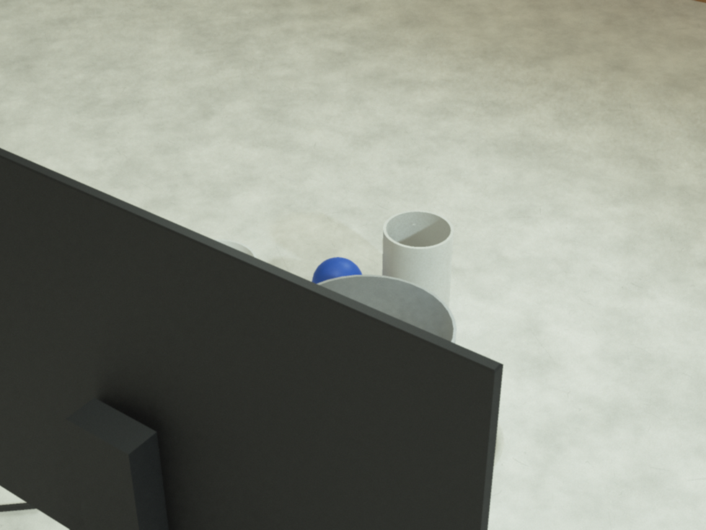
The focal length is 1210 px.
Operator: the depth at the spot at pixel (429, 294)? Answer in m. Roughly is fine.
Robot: 1.19 m.
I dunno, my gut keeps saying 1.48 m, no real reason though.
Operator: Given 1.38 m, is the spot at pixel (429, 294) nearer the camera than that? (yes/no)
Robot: Yes.
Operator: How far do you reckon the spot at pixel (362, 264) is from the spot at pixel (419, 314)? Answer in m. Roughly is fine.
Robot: 0.2 m.
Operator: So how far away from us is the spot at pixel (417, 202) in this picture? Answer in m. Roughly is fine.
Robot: 1.51 m.
